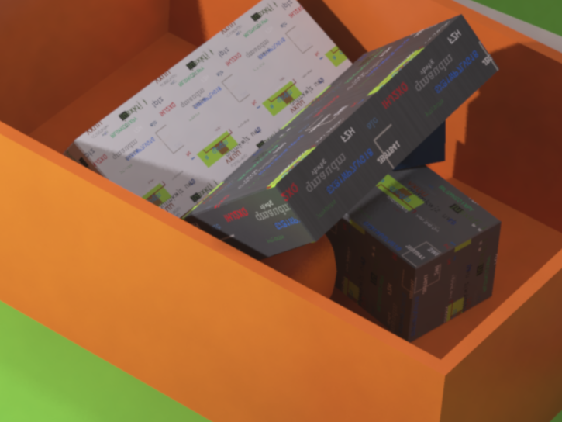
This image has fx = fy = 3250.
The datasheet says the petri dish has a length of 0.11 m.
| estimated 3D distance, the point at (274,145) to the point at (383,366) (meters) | 0.16 |
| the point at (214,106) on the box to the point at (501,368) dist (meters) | 0.26 |
